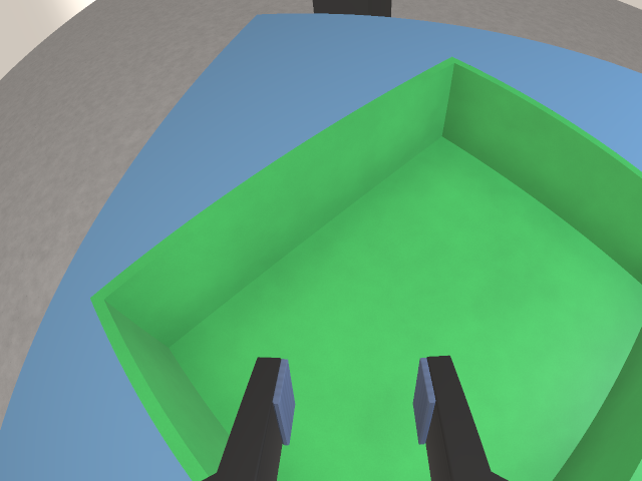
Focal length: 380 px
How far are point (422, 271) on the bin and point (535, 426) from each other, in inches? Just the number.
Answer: 4.9
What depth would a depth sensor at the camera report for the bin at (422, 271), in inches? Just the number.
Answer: 9.5
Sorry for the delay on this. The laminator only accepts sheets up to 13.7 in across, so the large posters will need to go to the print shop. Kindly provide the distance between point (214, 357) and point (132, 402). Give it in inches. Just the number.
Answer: 2.6
